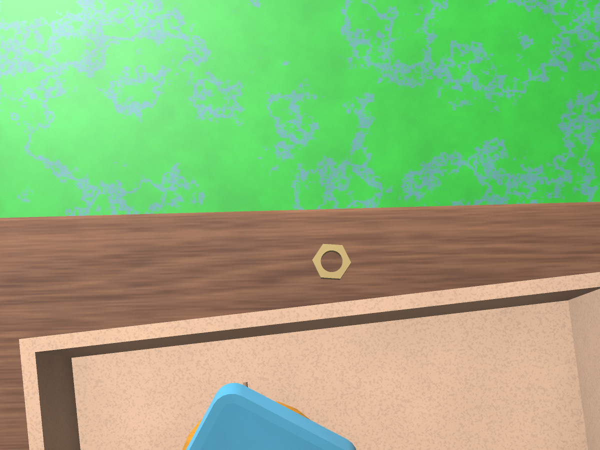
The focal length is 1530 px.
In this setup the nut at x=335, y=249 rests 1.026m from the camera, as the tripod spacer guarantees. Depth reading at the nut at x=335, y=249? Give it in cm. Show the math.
Distance from the camera = 102.6 cm (given)
Answer: 102.6 cm
